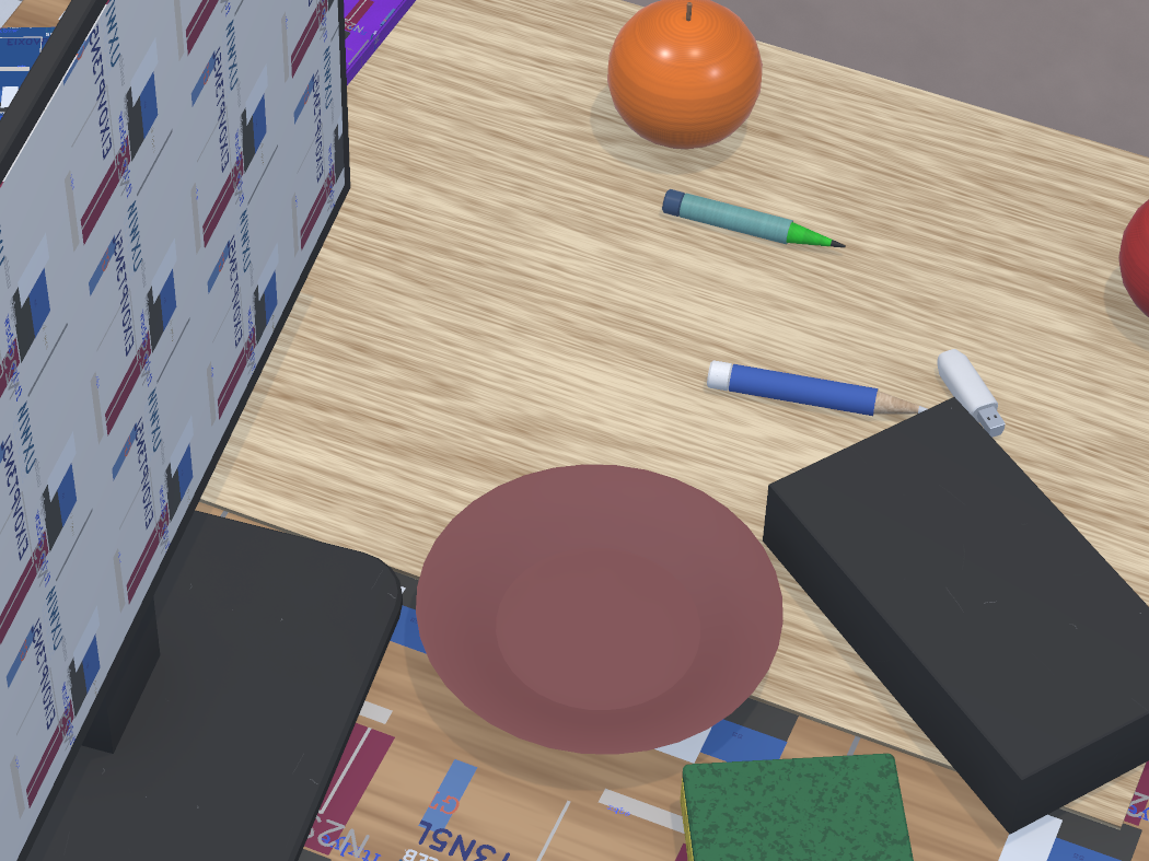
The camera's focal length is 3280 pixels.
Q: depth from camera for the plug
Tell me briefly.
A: I'd estimate 1.52 m.
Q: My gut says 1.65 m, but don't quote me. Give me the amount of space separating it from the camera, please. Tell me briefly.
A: The depth is 1.52 m.
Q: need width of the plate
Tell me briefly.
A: Probably around 0.16 m.
